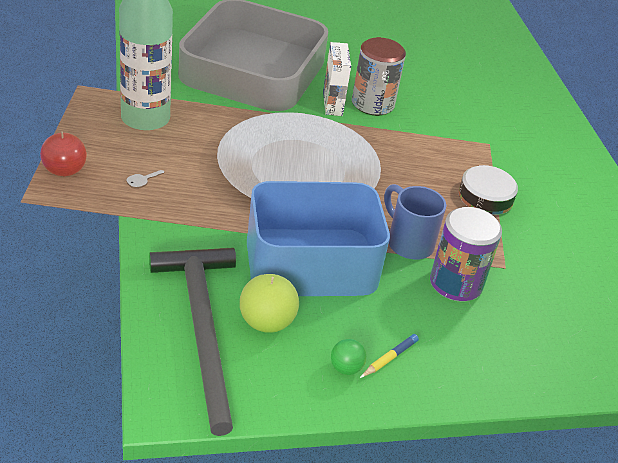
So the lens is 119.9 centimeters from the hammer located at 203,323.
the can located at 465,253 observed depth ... 126 centimeters
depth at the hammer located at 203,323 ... 119.9 centimeters
